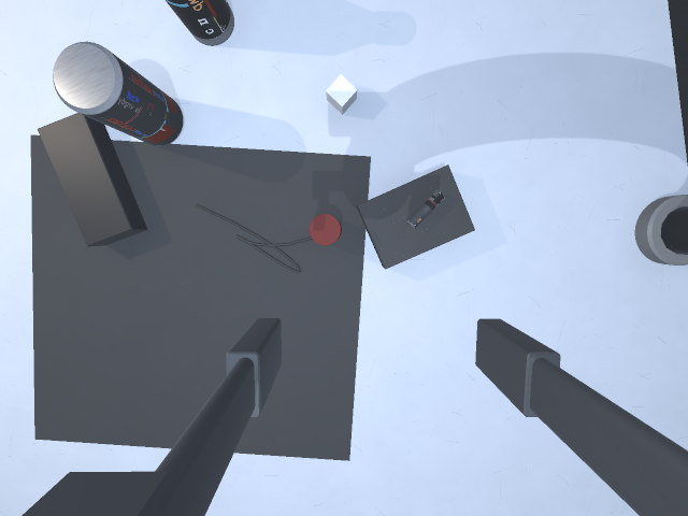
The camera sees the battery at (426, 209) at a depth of 38.3cm.
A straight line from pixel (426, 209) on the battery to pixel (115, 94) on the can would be 33.6cm long.
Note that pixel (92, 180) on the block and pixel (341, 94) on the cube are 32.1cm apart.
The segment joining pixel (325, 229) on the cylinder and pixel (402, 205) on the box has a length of 10.3cm.
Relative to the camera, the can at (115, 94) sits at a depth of 30.3cm.
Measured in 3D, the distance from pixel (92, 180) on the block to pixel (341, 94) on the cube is 32.1cm.
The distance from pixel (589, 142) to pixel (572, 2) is 17.4cm.
